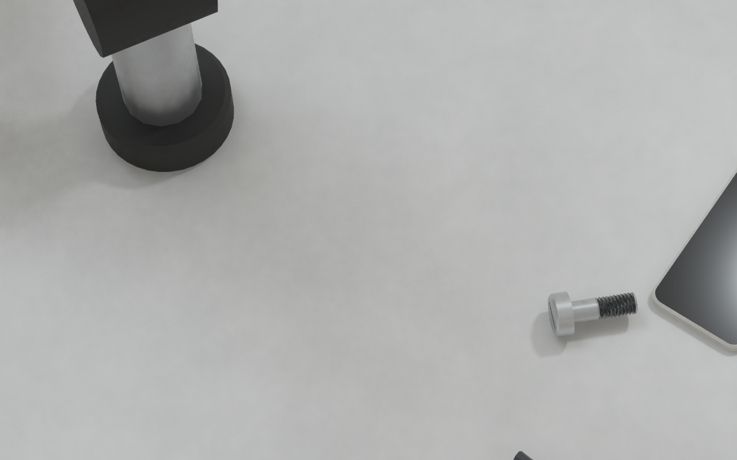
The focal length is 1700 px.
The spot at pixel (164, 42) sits 114.5 cm from the camera.
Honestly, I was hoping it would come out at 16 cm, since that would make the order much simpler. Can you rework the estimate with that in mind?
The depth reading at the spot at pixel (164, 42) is 114.5 cm.
